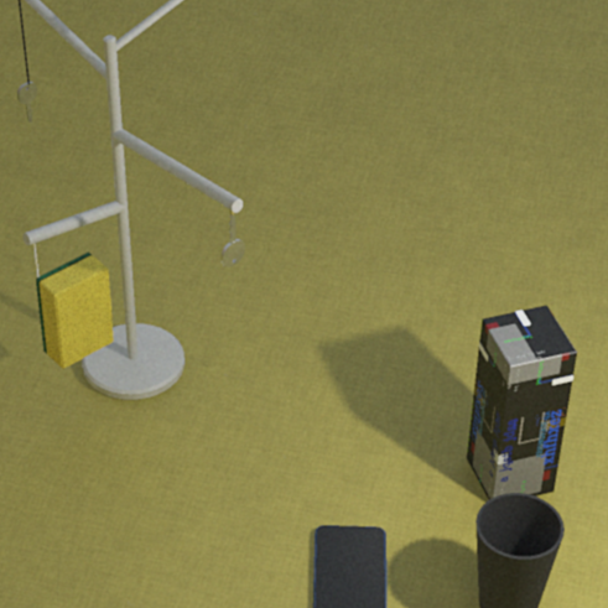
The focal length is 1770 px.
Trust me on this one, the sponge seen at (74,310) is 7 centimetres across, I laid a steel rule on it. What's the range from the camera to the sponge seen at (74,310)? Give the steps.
Real span ≈ 7.0 cm (given)
Opposite edges: (40, 314), (110, 306)
Apparent span = √((110 - 40)² + (314 - 306)²) = 70 px
Depth = focal length · real span / apparent span = 1770 · 7.0 / 70 = 177.0 cm
